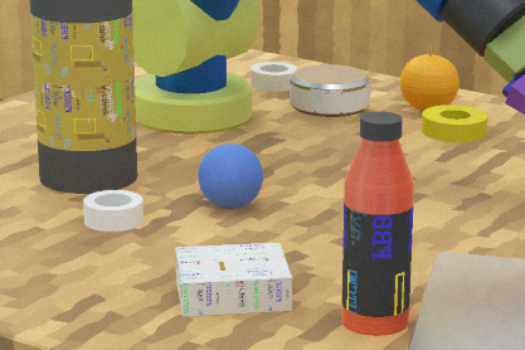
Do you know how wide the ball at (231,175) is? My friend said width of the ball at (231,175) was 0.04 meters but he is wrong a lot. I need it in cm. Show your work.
Depth: about 134.9 cm
Edge pixels: (207, 153), (252, 198)
Span in the image = sqrt((252 - 207)^2 + (198 - 153)^2) = 64 px
Focal length: about 1570 px
Physical span = depth * span in the image / focal length = 134.9 * 64 / 1570 = 5.5 cm
